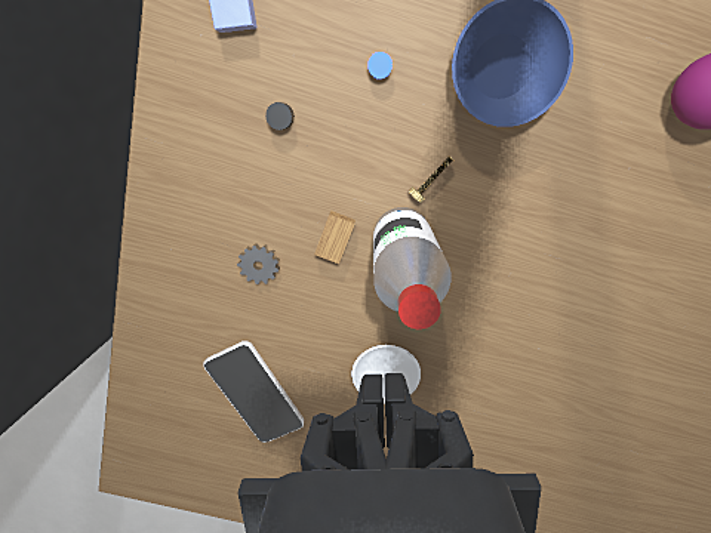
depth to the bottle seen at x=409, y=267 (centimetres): 32.7
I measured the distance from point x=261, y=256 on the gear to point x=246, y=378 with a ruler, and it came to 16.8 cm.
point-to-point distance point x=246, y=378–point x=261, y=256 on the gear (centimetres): 16.8
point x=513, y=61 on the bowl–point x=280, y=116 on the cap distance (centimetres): 23.3
